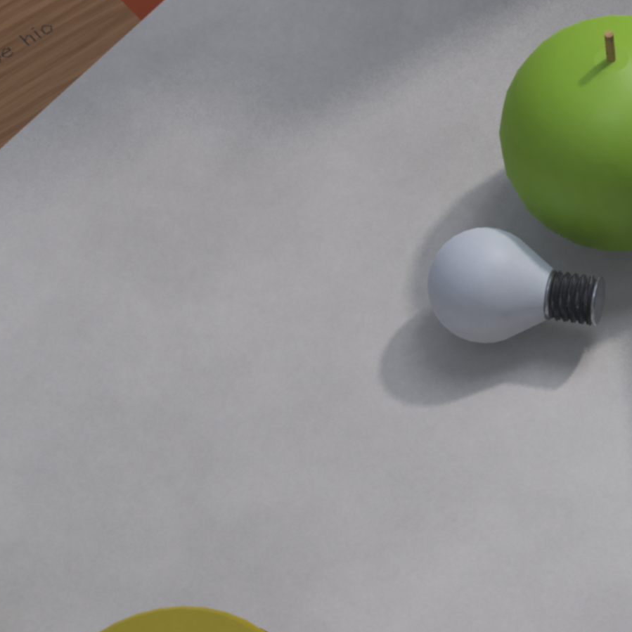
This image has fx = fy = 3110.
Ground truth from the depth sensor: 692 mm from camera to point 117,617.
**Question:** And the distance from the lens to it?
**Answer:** From what you told me, 692 mm.

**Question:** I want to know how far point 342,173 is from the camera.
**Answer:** That's 762 mm.

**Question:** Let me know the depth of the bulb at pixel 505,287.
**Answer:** The camera is 705 mm from the bulb at pixel 505,287.

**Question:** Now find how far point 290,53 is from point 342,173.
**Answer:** I get 43 mm.

